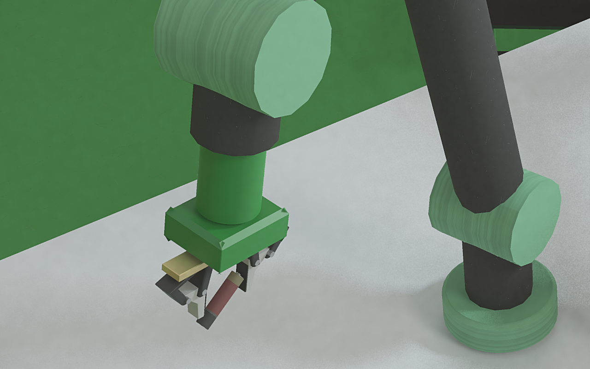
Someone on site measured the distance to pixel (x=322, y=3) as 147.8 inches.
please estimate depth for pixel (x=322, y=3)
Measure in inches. 147.8
